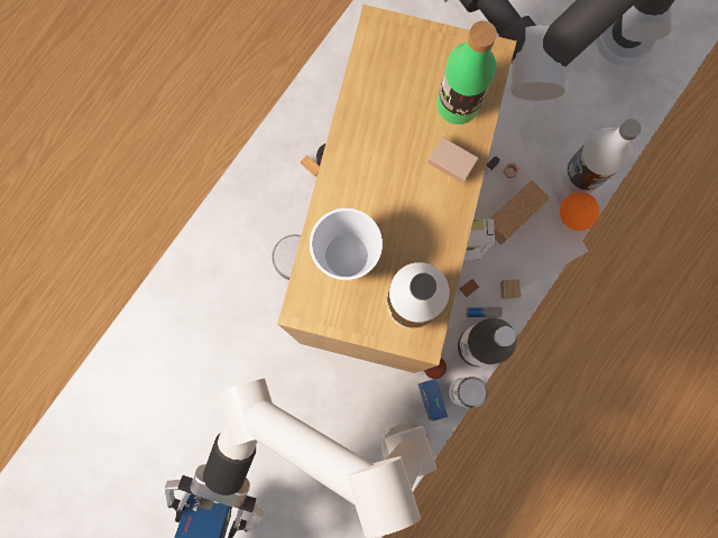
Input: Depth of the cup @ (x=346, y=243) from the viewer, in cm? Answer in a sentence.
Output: The cup @ (x=346, y=243) has a depth from the camera of 113.9 cm.
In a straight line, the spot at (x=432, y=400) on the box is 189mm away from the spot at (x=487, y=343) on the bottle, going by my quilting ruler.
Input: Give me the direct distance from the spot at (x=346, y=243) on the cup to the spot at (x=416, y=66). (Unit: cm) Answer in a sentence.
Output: A string stretched from the spot at (x=346, y=243) on the cup to the spot at (x=416, y=66) would measure 26.6 cm.
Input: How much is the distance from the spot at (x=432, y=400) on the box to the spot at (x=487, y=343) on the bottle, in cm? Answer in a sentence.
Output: The distance from the spot at (x=432, y=400) on the box to the spot at (x=487, y=343) on the bottle is 18.9 cm.
